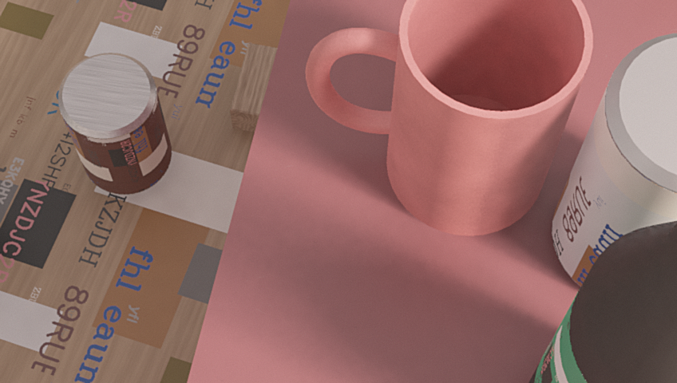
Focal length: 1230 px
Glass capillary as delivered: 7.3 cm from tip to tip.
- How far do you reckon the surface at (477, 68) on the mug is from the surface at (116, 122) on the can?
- 43.5 cm.
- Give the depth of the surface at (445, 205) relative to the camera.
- 51.6 cm.
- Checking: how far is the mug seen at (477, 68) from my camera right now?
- 54.2 cm.
